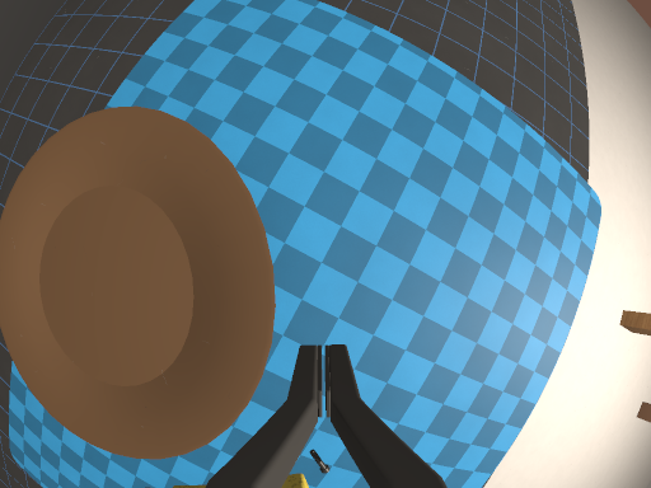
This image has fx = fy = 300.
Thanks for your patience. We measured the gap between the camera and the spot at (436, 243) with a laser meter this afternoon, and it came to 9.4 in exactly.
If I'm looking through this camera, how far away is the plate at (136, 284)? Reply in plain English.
The camera is 8.1 in from the plate at (136, 284).
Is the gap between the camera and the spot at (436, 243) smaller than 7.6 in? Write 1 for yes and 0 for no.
0
